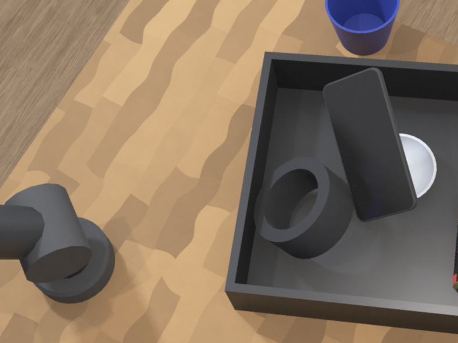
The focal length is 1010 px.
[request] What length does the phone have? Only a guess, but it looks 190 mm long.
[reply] About 161 mm.
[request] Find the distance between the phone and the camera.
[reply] 1106 mm from the camera.
